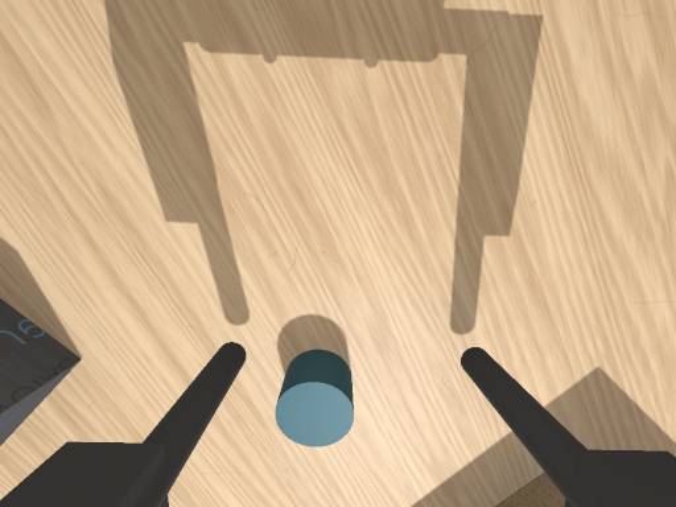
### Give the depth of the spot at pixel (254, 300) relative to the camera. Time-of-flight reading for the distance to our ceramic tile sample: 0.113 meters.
0.13 meters

